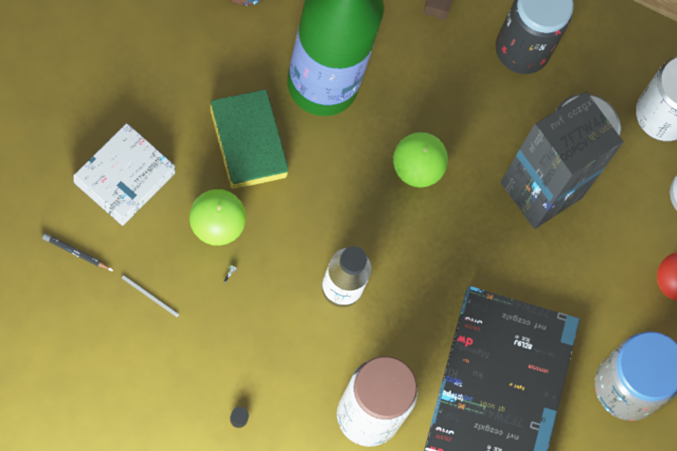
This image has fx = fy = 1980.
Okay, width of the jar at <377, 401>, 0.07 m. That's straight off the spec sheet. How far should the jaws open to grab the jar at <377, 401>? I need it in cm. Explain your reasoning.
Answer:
Real size = 7.0 cm (from the question)
So the width is 7.0 cm.
